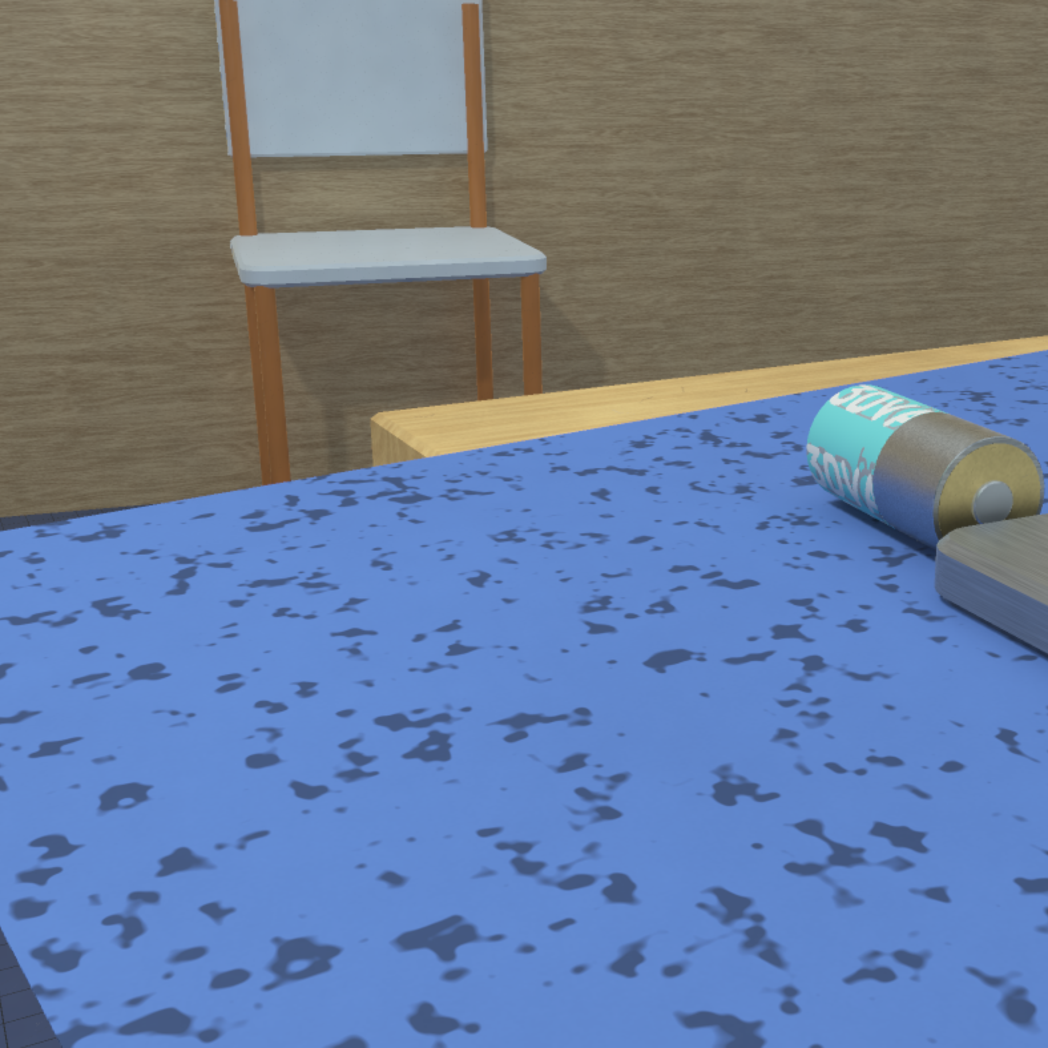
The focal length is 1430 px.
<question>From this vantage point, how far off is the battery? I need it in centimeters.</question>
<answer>The camera is separated from the battery by 27.6 cm.</answer>
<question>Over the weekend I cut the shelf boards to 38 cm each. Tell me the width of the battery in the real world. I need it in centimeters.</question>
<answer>For the battery, the width is 2.5 cm.</answer>
